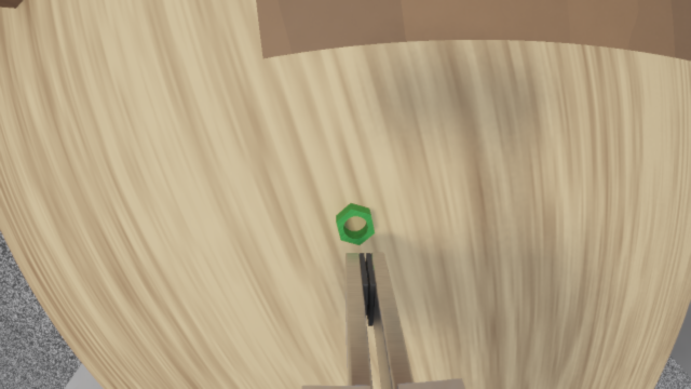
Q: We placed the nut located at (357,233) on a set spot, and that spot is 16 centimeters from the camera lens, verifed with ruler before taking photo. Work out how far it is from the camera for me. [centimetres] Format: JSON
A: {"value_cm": 16}
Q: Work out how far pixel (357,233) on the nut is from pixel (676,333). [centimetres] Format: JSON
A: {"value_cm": 37.2}
